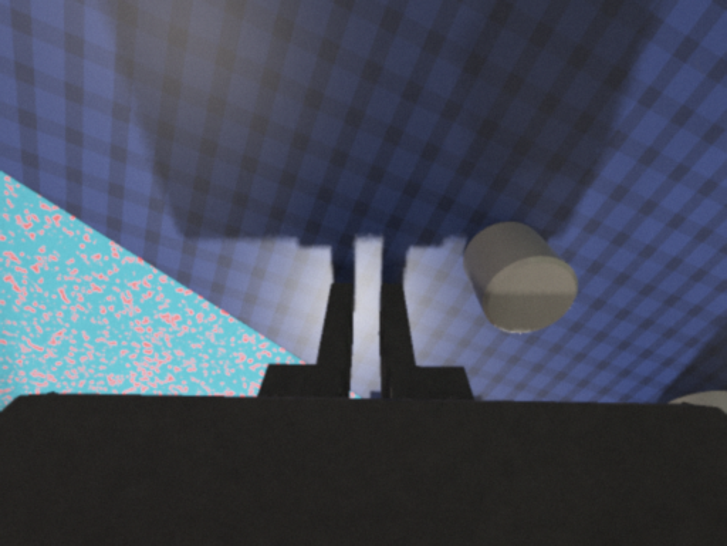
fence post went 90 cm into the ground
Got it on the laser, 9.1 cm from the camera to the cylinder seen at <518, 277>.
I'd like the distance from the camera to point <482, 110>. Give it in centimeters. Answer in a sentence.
The depth is 9.3 cm.
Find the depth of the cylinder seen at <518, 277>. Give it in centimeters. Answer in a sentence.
That's 9.1 cm.
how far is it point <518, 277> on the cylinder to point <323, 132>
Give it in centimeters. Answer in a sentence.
I get 6.5 cm.
